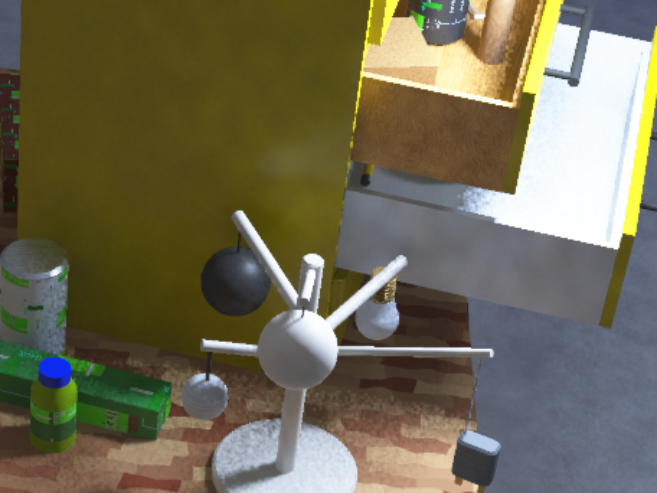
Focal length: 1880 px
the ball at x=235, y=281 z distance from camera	1.75 m.
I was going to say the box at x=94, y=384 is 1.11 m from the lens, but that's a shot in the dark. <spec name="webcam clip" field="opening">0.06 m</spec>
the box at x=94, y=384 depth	1.81 m.
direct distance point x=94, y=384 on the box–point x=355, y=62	0.41 m.
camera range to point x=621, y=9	4.59 m.
